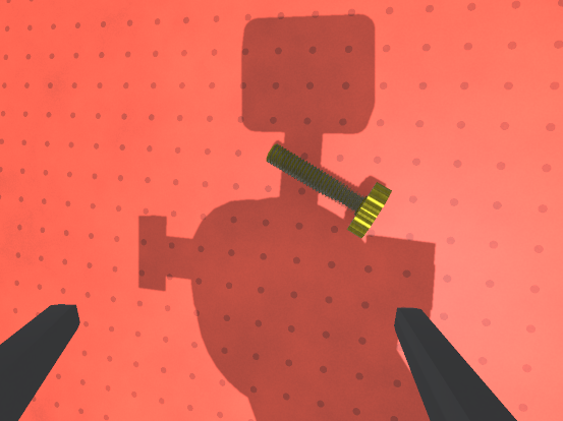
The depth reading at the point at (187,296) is 0.18 m.
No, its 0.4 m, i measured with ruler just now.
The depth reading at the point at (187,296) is 0.4 m.
